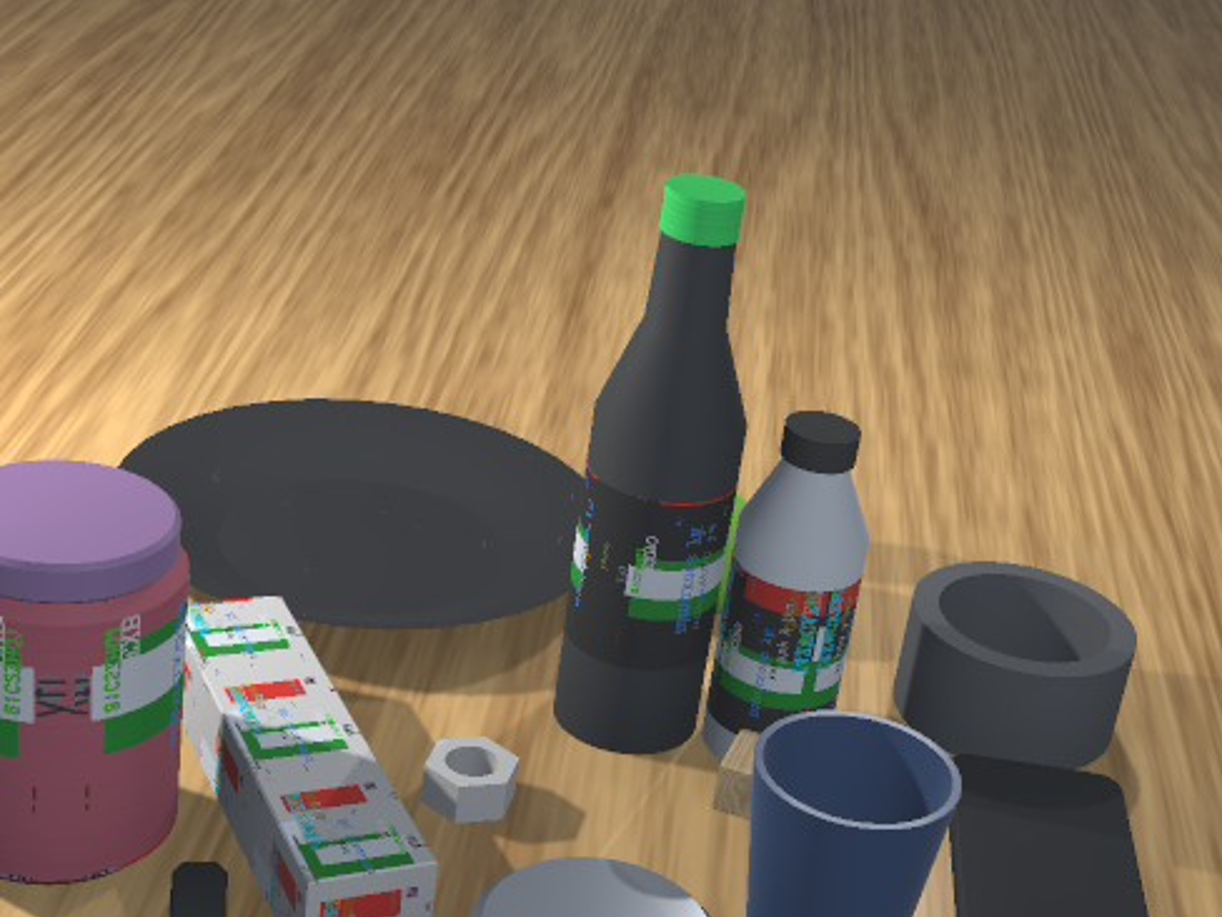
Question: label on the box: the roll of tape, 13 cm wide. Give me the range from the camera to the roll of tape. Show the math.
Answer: Real size = 13.0 cm, as given
Edge pixels: (902, 641), (1123, 689)
Apparent size = √((1123 - 902)² + (689 - 641)²) = 226 px
Focal length ≈ 2240 px
Distance from the camera = focal length · real size / apparent size = 2240 · 13.0 / 226 = 128.8 cm
